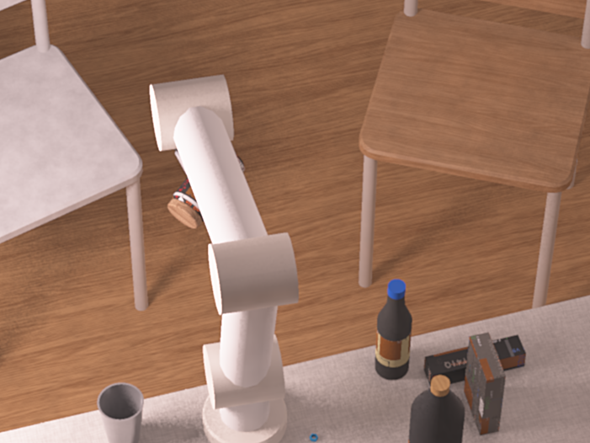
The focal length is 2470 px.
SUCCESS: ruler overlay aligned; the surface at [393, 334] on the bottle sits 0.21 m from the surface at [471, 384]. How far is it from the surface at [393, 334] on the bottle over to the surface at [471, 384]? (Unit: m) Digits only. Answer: 0.21
